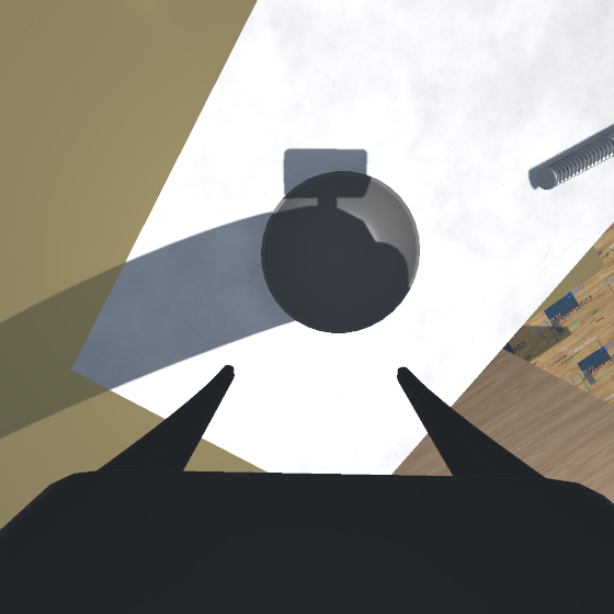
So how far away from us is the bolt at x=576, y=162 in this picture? About 21.6cm from the camera.
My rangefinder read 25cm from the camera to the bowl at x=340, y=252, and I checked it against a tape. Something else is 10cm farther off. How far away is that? That comes to 35cm.
